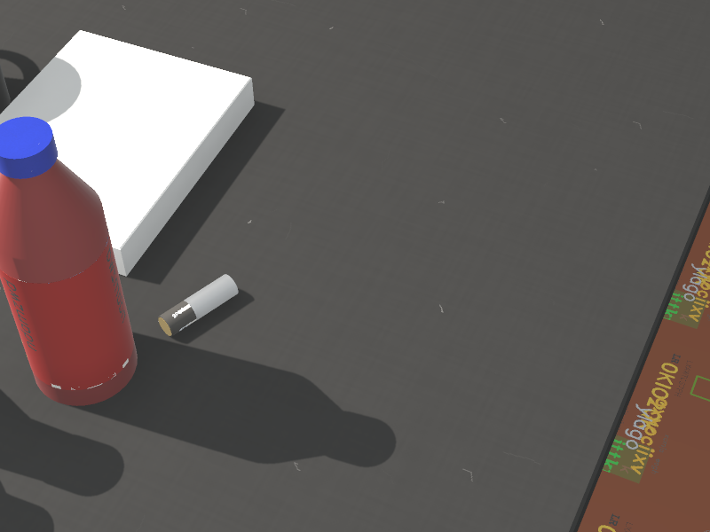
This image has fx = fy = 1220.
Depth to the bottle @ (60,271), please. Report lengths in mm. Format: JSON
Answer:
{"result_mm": 614}
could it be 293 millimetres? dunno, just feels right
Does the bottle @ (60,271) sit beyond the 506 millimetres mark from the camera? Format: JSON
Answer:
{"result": true}
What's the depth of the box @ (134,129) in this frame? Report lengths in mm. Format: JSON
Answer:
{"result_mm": 814}
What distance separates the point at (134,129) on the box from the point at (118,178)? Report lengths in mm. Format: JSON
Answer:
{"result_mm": 48}
